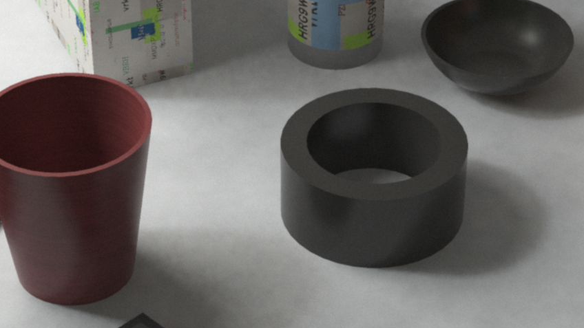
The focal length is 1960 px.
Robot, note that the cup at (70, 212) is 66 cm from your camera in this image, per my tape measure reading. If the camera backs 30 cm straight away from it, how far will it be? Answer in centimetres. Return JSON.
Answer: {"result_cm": 96}
